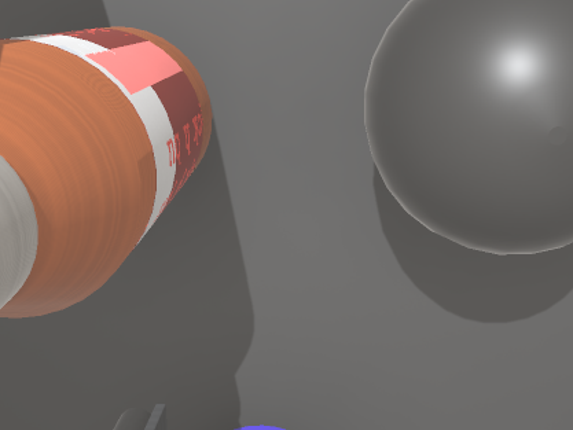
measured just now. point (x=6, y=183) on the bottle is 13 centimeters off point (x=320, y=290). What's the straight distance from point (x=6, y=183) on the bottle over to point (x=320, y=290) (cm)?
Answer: 13 centimeters.
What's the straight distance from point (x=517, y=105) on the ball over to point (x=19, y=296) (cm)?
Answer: 9.4 centimeters.
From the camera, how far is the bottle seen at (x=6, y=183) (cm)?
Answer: 9.9 centimeters.
